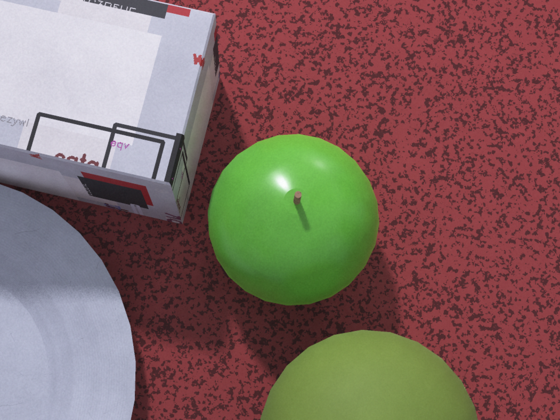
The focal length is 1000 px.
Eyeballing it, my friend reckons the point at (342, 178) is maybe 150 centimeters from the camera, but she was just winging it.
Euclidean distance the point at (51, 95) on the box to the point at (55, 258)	7.5 centimeters
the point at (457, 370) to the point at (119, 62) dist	18.5 centimeters
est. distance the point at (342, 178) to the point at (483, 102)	10.1 centimeters
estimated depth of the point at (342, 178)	37.2 centimeters
